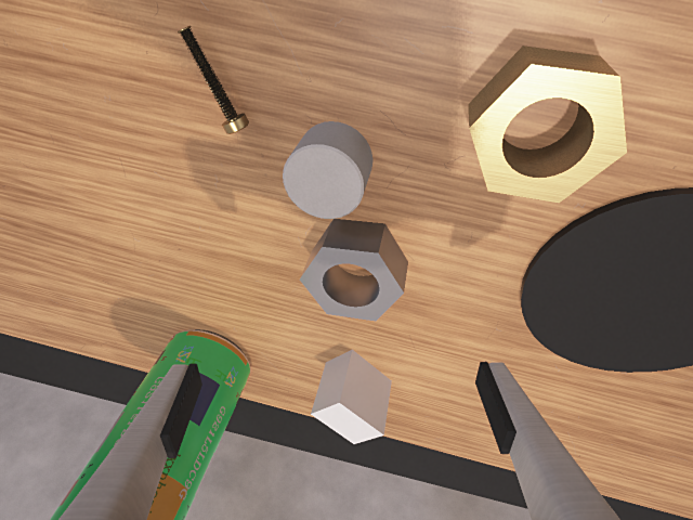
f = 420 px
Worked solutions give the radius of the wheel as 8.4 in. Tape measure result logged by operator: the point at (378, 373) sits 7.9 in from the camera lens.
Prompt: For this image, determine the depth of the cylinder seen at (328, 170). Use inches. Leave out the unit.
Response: 4.6

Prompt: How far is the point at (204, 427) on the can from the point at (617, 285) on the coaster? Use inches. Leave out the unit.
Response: 6.6

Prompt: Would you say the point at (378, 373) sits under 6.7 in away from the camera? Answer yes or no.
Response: no

